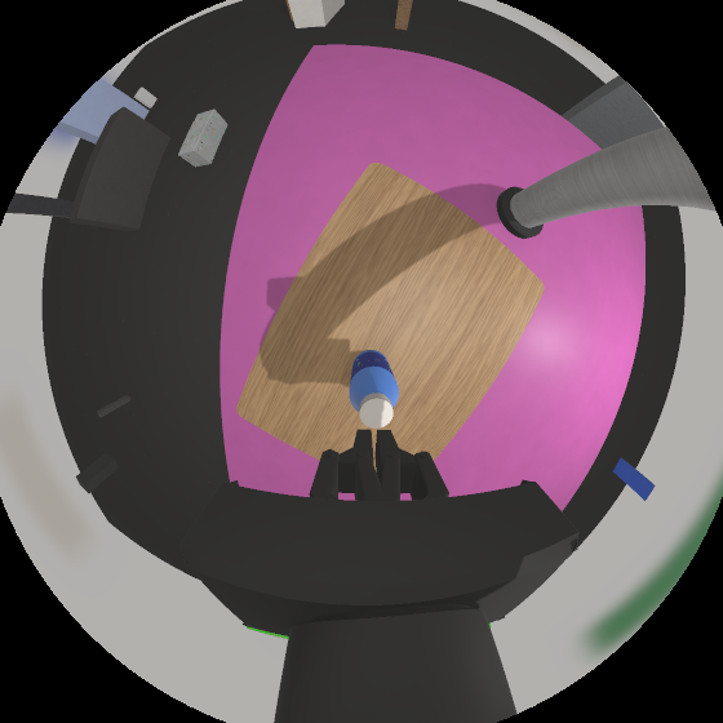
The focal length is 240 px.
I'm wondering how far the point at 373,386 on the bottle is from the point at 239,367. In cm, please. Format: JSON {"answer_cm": 24.6}
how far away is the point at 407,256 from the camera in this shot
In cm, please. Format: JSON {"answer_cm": 31.3}
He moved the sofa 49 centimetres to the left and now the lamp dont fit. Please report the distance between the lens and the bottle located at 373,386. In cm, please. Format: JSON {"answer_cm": 22.8}
